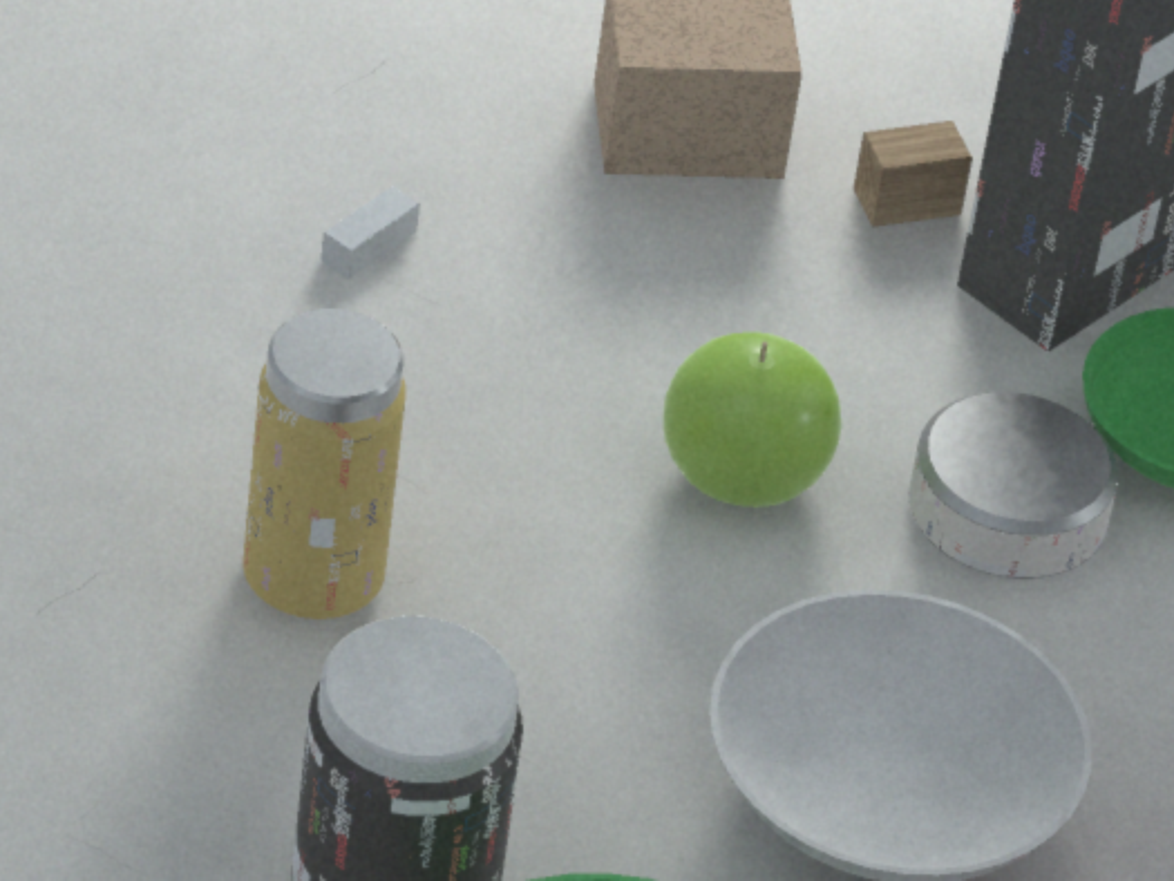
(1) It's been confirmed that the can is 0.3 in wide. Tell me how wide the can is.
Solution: It looks closer to 0.3ft, so I'd double-check that 0.3 in.
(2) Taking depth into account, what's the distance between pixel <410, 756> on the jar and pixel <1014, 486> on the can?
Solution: 1.2ft
